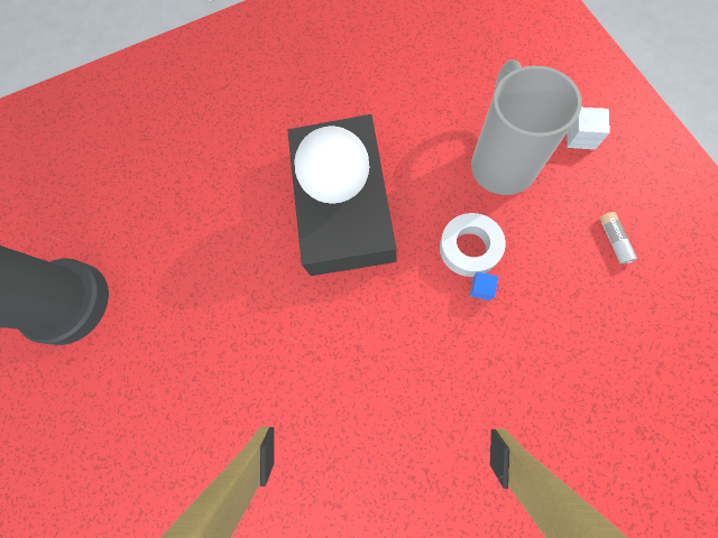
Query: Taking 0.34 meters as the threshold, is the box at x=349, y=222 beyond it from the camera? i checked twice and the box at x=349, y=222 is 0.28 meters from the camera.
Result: No
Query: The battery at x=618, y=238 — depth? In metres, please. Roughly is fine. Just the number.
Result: 0.28
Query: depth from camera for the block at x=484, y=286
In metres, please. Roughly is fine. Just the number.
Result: 0.28
